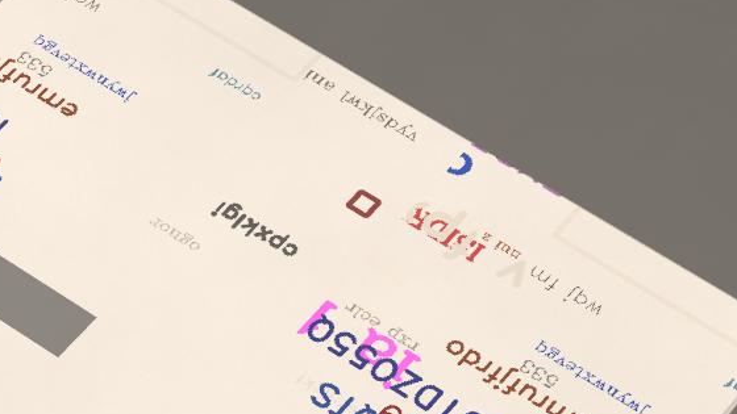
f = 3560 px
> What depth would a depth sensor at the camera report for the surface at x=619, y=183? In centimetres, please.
75.5
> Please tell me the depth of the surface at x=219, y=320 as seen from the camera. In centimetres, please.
64.8
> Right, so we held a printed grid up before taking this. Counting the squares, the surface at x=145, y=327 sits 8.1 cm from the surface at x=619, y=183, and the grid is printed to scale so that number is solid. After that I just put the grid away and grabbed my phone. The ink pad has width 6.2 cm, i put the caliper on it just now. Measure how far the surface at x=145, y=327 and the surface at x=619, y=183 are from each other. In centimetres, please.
8.1
